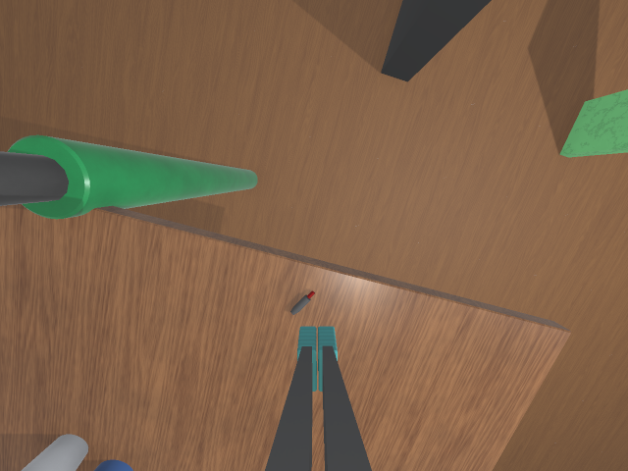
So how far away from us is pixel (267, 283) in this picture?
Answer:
31.9 centimetres
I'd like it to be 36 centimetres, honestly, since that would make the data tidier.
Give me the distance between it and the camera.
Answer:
31.9 centimetres
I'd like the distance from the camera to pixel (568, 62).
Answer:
108.4 centimetres
